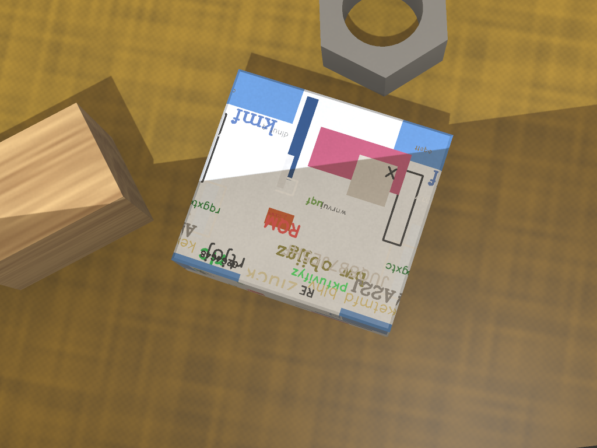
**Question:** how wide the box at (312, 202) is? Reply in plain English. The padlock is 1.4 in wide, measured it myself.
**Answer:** The width of the box at (312, 202) is 2.6 in.

